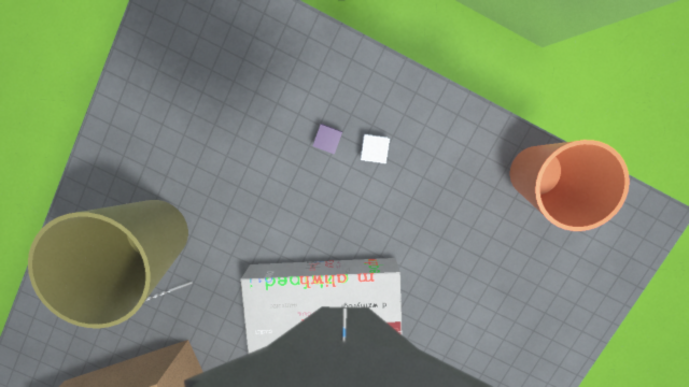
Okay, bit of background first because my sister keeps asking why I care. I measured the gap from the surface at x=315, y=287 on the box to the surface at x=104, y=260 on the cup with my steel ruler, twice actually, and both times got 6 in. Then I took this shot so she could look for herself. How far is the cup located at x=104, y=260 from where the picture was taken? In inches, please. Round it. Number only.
12
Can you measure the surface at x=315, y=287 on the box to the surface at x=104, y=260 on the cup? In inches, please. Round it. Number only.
6
